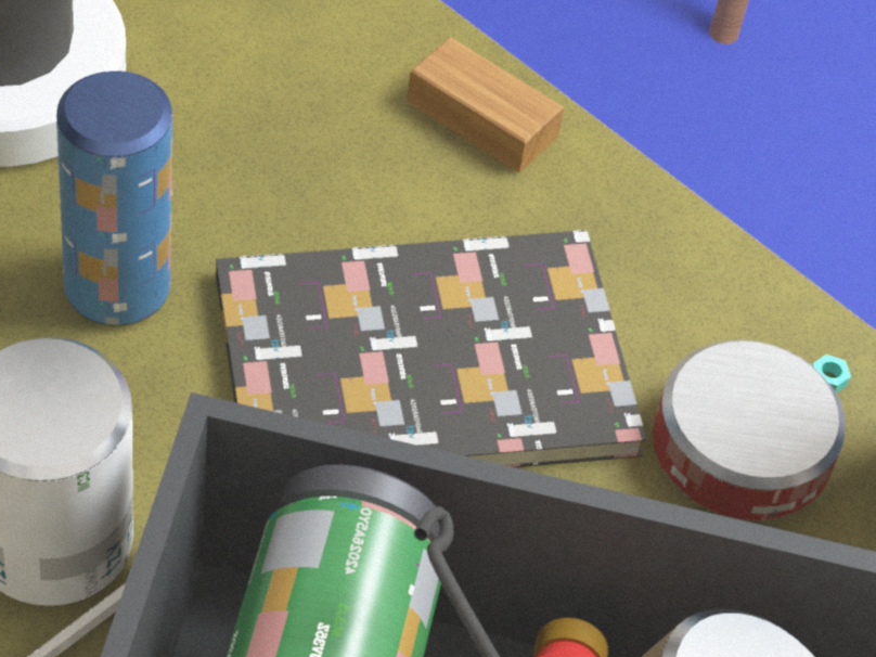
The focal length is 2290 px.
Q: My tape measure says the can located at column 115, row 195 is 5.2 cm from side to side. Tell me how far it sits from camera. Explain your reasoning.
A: True span ≈ 5.2 cm (given)
Opposite edges: (60, 197), (170, 197)
Apparent span = 170 − 60 = 110 px
Distance = focal length × true span / apparent span = 2290 × 5.2 / 110 = 108.3 cm
